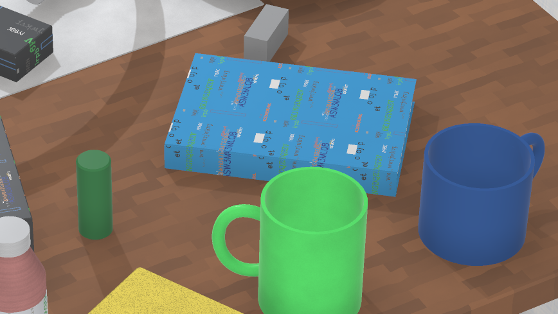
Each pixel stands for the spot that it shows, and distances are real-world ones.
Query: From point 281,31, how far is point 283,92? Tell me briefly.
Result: Just about 0.11 metres.
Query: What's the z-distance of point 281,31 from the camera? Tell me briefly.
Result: Roughly 2 metres.
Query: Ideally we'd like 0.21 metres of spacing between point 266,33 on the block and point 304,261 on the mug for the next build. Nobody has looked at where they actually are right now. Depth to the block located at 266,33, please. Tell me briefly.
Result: The depth is 1.97 metres.
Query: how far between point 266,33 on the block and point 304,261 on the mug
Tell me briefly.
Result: That's roughly 0.36 metres.
